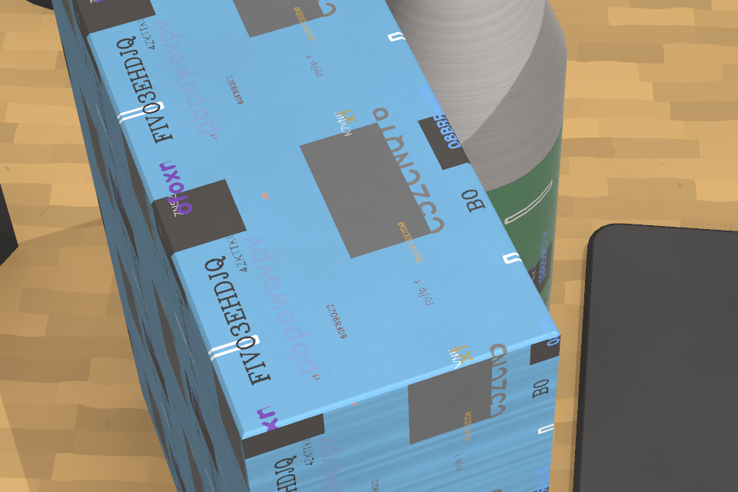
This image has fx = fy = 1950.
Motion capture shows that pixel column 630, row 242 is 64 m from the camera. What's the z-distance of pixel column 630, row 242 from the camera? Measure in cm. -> 64 m can't be right. It looks like about 63.5 cm.
